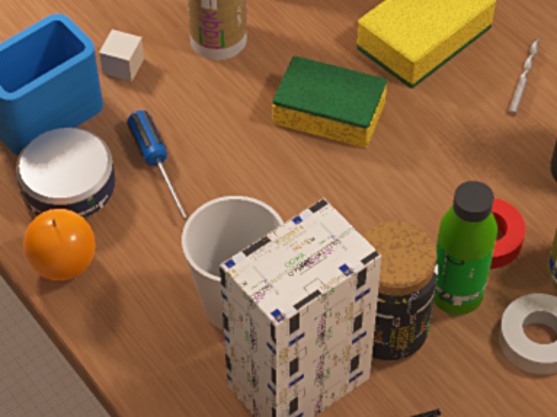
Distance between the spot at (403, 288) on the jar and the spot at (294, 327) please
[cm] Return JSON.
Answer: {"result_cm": 11.7}
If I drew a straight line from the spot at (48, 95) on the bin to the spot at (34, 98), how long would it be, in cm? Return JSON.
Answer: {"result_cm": 1.6}
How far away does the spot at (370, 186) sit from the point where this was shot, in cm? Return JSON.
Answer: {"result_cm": 130.1}
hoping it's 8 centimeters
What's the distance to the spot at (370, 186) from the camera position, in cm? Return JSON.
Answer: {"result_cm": 130.1}
